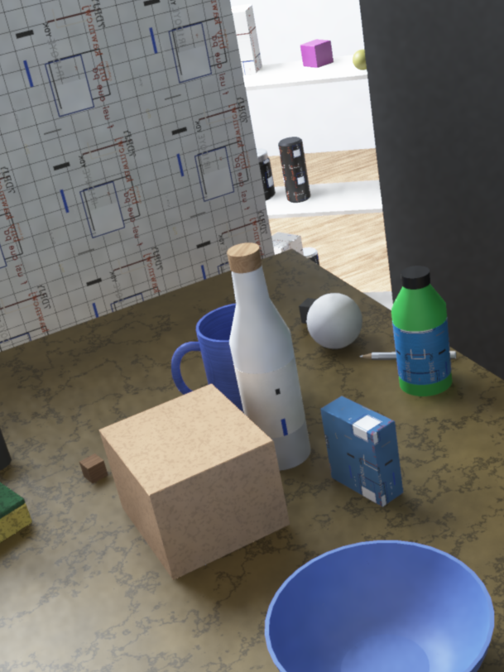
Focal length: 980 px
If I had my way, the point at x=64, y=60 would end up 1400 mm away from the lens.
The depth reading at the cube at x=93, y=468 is 1016 mm.
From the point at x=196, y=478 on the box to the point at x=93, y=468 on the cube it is 215 mm.
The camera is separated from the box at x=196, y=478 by 836 mm.
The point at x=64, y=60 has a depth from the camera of 1333 mm.
